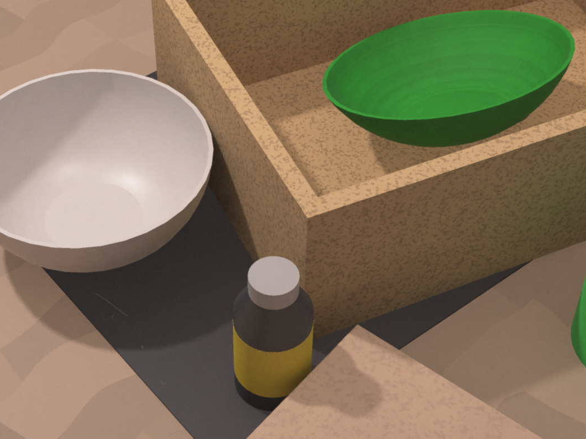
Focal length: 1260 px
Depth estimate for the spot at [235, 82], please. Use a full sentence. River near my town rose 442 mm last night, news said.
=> The spot at [235, 82] has a depth from the camera of 817 mm.
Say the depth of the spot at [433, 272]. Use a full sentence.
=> The distance from the camera to the spot at [433, 272] is 833 mm.
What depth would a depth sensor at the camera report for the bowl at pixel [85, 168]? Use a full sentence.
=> Relative to the camera, the bowl at pixel [85, 168] sits at a depth of 920 mm.
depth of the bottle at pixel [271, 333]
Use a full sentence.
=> Along the camera's viewing axis, the bottle at pixel [271, 333] is 732 mm out.
